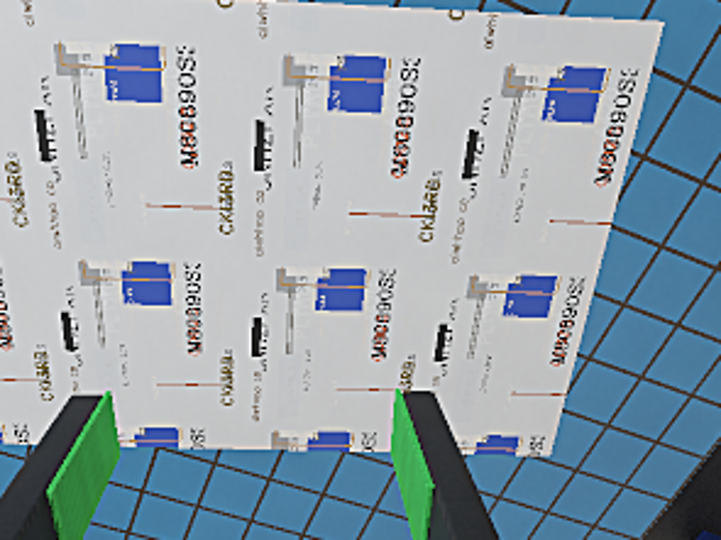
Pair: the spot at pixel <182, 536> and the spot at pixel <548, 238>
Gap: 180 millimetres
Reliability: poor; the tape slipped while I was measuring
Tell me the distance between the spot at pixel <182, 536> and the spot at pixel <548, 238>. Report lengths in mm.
Approximately 250 millimetres
